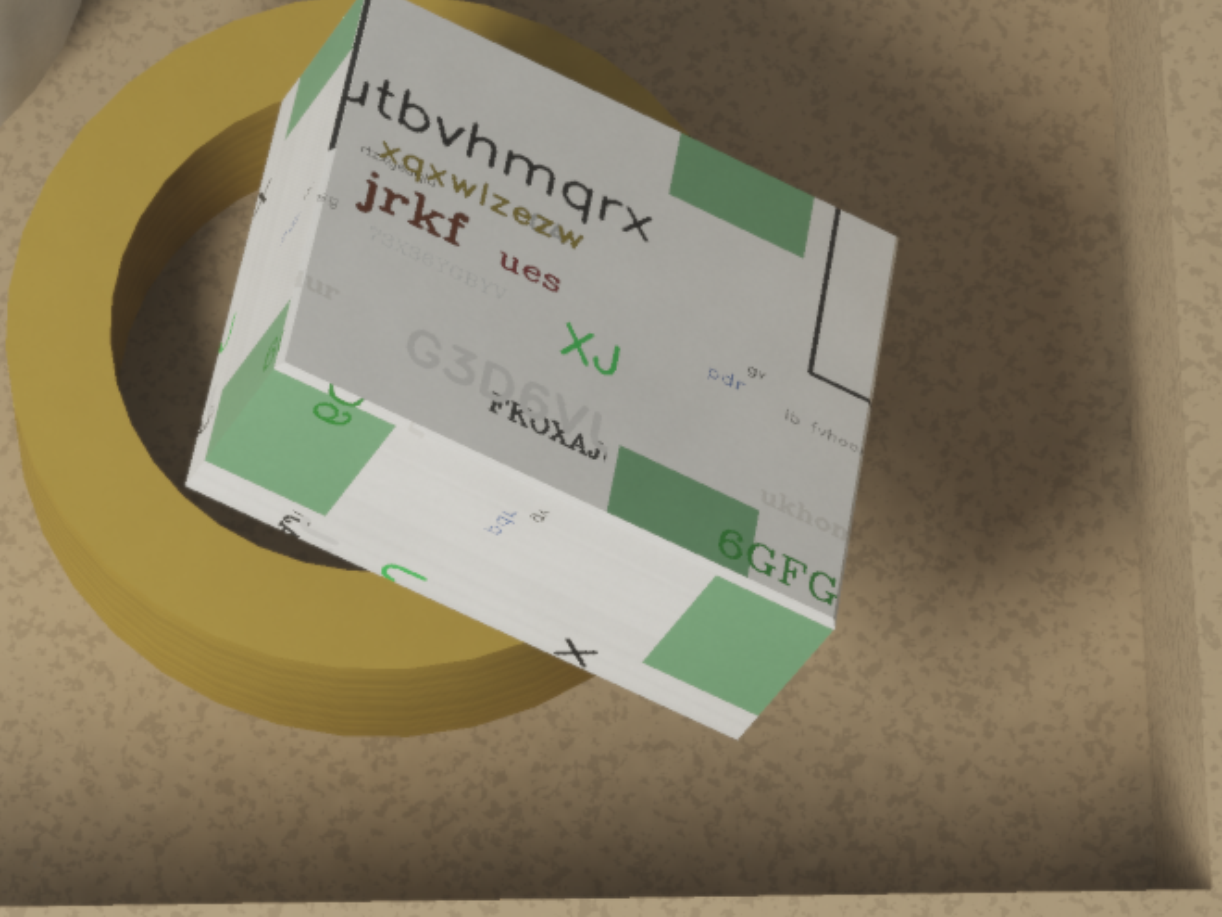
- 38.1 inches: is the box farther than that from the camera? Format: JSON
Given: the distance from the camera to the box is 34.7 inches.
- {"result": false}
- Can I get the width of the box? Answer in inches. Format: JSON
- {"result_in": 3.1}
